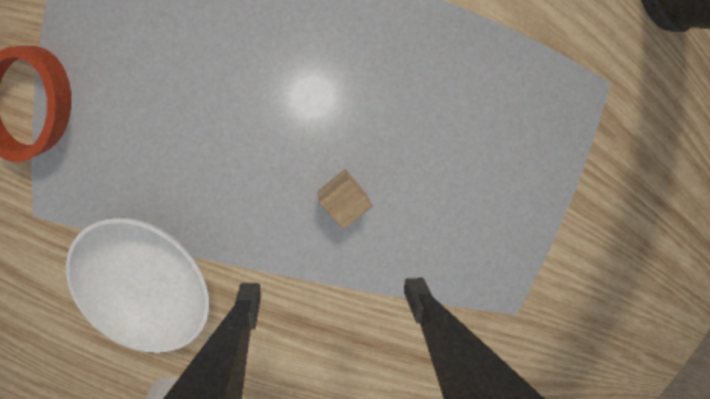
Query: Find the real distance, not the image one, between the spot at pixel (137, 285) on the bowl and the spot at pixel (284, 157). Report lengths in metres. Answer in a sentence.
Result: From the spot at pixel (137, 285) on the bowl to the spot at pixel (284, 157) it is 0.172 meters.
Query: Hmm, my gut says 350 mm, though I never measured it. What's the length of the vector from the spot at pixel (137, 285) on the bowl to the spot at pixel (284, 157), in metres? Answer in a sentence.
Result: In the real scene, the spot at pixel (137, 285) on the bowl and the spot at pixel (284, 157) are separated by 0.172 meters, point to point.
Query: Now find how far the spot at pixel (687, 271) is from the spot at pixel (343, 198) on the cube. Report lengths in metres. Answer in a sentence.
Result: As the crow flies, the spot at pixel (343, 198) on the cube to the spot at pixel (687, 271) is 0.494 meters.
